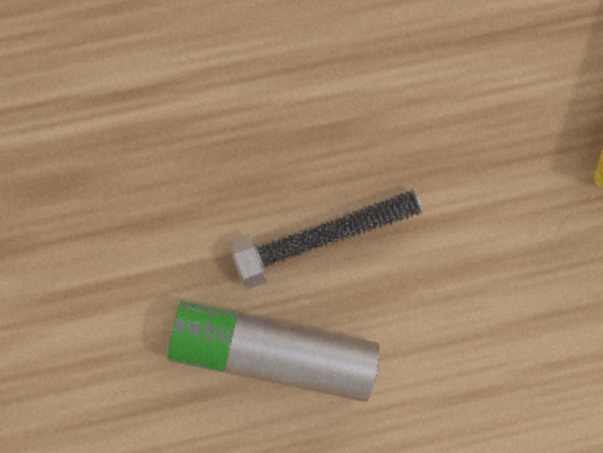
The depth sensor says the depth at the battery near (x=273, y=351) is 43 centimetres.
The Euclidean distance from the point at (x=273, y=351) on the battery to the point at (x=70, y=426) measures 9.6 centimetres.
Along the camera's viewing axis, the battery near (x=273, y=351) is 43 centimetres out.
